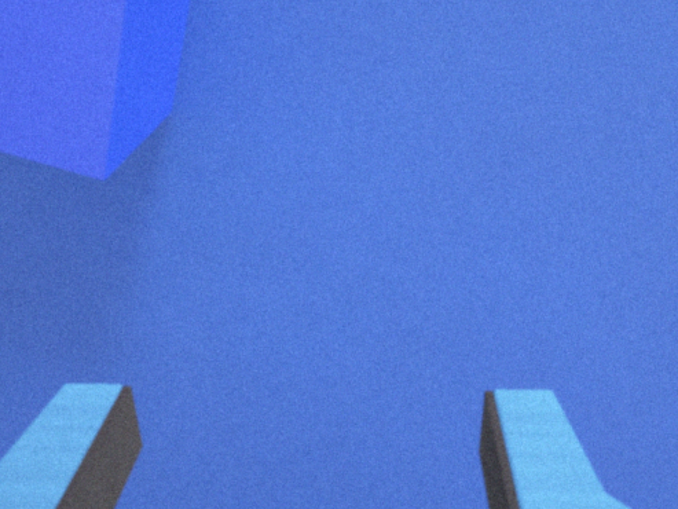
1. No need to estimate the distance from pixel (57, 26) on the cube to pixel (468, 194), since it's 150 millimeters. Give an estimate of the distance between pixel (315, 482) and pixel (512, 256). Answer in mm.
157
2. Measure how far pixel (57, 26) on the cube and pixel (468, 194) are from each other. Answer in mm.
150
